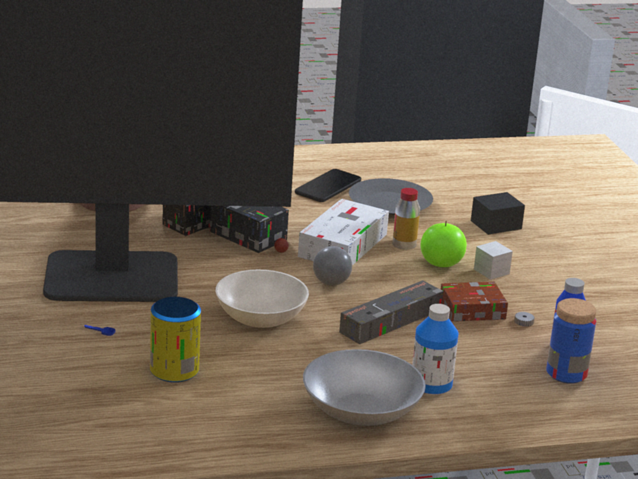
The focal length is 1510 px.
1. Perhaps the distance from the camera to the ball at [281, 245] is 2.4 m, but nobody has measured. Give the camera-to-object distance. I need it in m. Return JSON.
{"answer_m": 2.65}
